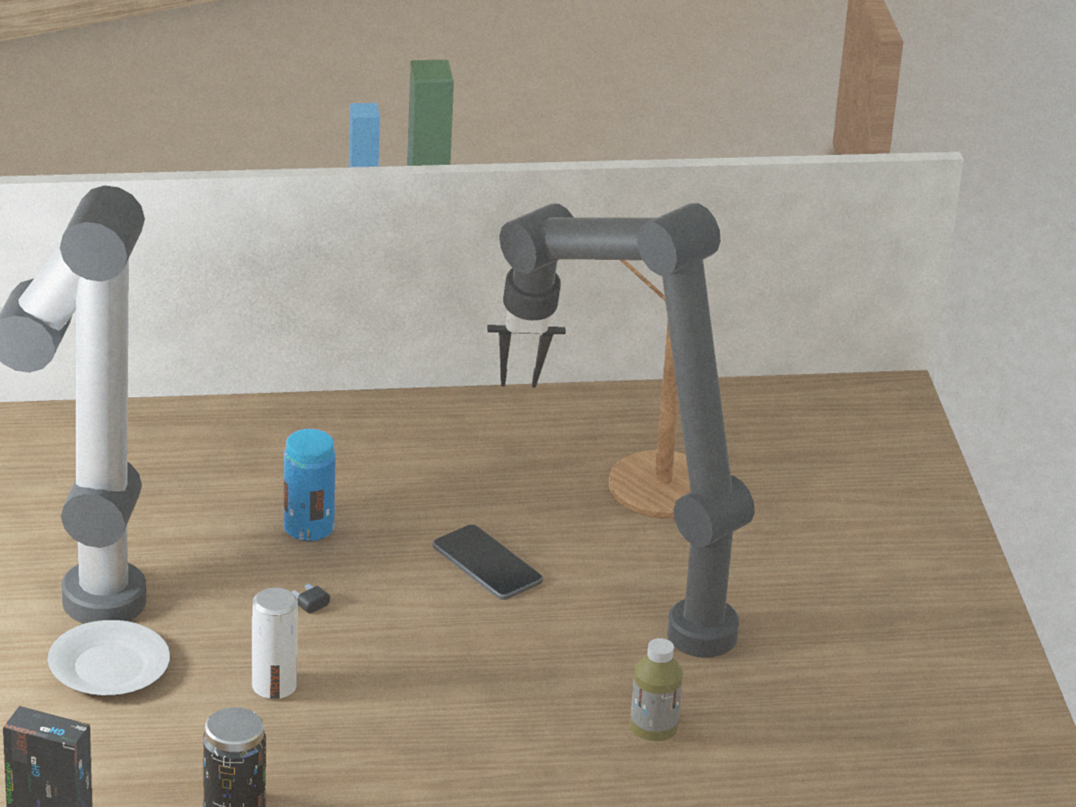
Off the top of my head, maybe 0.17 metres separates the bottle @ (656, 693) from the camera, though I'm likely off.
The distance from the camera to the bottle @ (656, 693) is 4.07 metres.
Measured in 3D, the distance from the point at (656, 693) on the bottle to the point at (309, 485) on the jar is 0.57 metres.
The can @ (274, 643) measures 0.05 metres across.
